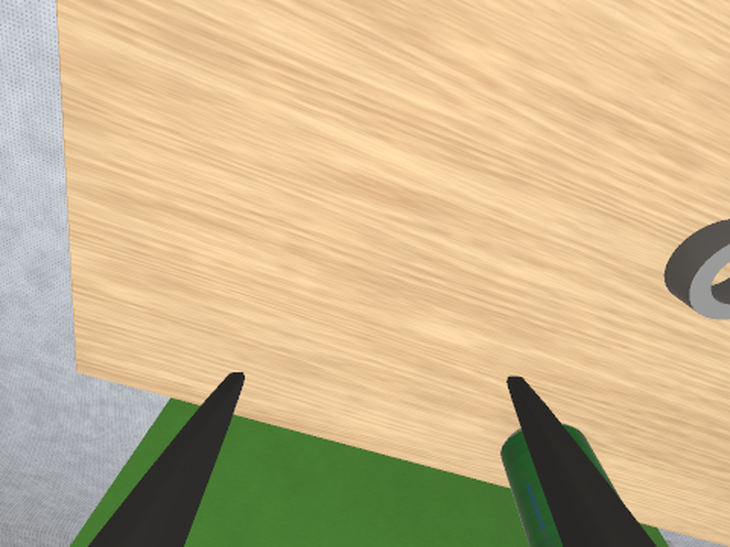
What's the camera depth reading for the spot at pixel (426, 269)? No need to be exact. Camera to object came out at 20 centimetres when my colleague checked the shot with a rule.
20 centimetres
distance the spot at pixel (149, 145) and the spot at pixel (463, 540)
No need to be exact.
approx. 63 centimetres
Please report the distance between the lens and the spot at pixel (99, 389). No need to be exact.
approx. 117 centimetres
